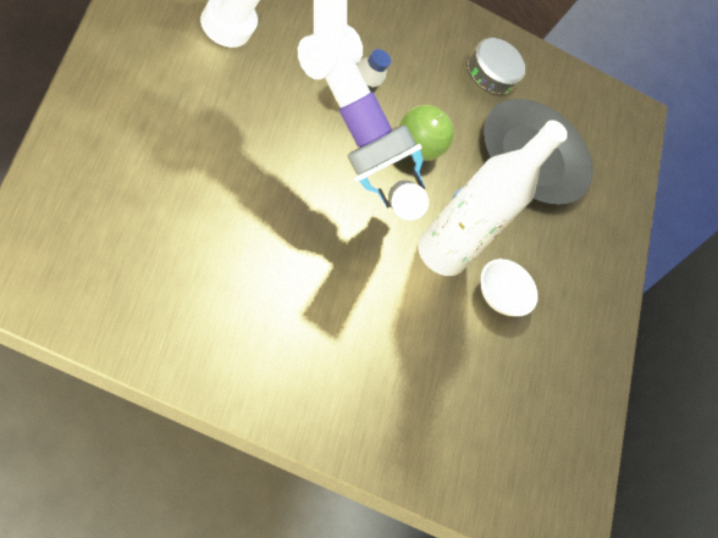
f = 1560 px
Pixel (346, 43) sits 1.99 m from the camera.
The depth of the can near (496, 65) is 2.33 m.
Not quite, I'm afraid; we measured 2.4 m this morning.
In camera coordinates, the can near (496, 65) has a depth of 2.4 m.
